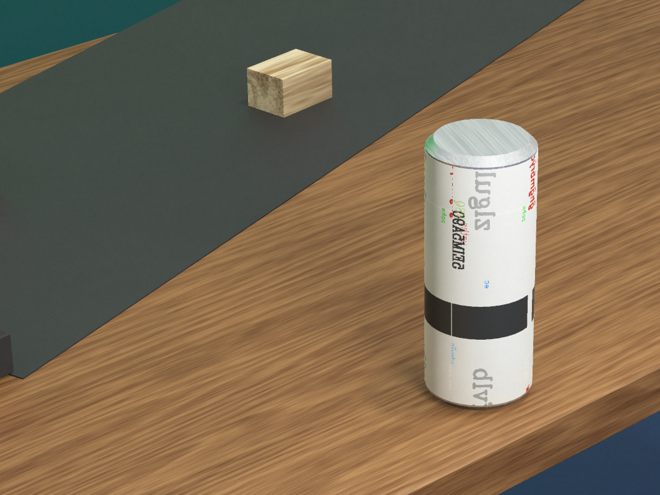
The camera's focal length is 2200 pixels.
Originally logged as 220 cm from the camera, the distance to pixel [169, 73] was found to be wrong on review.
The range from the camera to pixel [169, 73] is 147.7 cm.
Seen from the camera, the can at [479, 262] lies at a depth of 102.6 cm.
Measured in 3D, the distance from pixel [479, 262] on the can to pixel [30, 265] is 30.3 cm.
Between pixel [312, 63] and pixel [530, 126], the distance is 14.7 cm.
